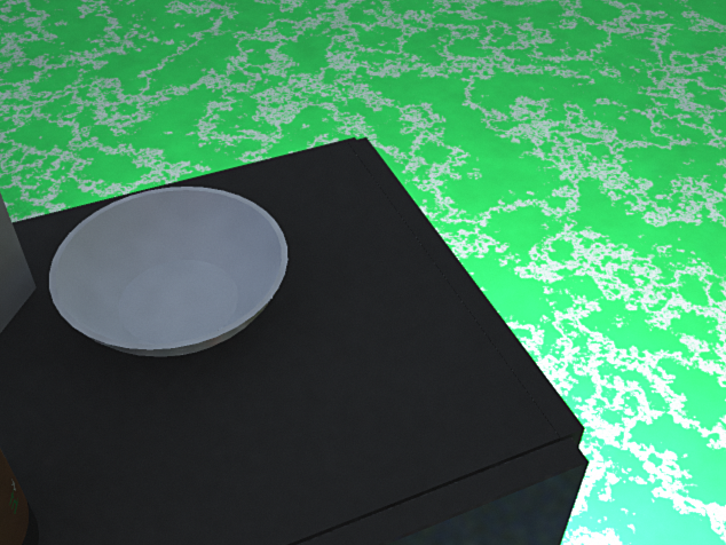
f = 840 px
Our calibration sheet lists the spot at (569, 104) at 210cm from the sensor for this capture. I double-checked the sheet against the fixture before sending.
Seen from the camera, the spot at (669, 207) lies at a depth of 181.7cm.
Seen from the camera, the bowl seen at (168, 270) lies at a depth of 57.7cm.
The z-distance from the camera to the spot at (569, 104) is 210cm.
